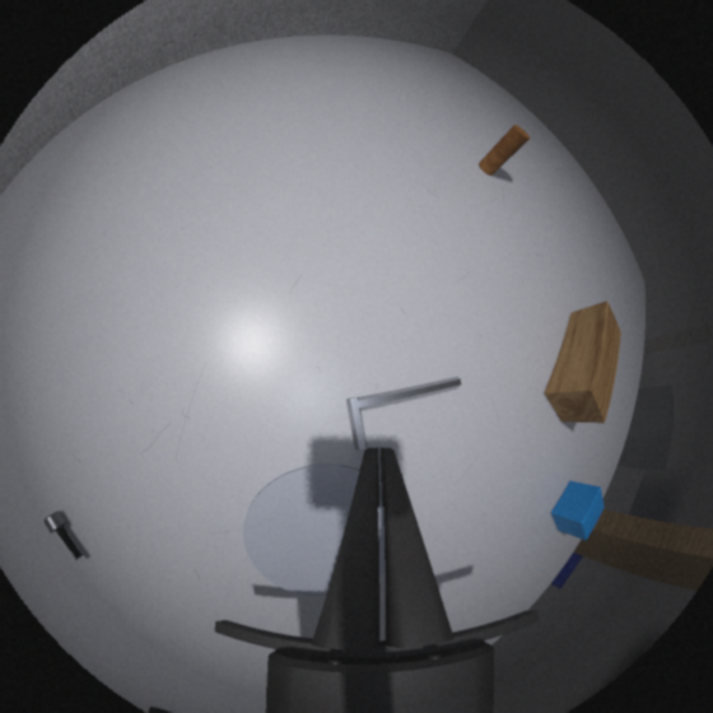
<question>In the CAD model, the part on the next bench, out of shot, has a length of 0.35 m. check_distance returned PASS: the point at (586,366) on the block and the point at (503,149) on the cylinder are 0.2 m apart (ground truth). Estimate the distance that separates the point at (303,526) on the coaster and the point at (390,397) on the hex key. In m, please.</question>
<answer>About 0.08 m</answer>
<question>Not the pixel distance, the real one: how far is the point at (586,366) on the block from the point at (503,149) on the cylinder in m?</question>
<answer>0.2 m</answer>
